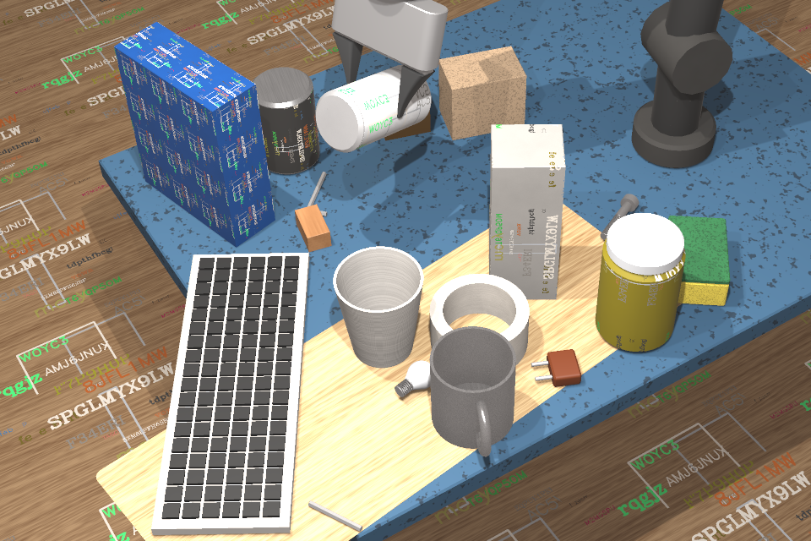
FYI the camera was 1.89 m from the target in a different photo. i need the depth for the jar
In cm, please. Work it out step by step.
Physical size ≈ 8.0 cm
Opposite edges: (599, 275), (679, 288)
Size in pixels = sqrt((679 - 599)^2 + (288 - 275)^2) = 81 px
Focal length ≈ 1350 px
Depth = focal length * physical size / size in pixels = 1350 * 8.0 / 81 = 133.3 cm
